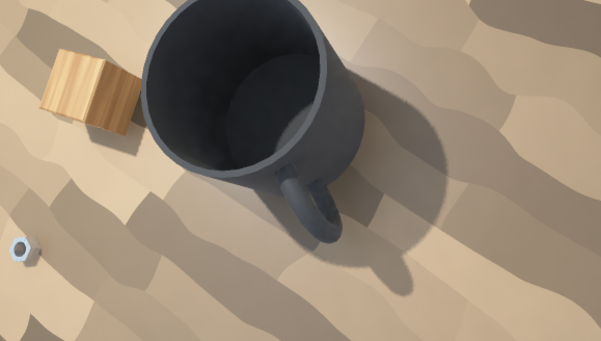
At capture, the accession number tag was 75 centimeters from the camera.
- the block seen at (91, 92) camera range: 30 centimeters
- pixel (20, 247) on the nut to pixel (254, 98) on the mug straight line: 19.7 centimeters
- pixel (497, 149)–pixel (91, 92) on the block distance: 23.8 centimeters
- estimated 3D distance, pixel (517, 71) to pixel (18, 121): 34.3 centimeters
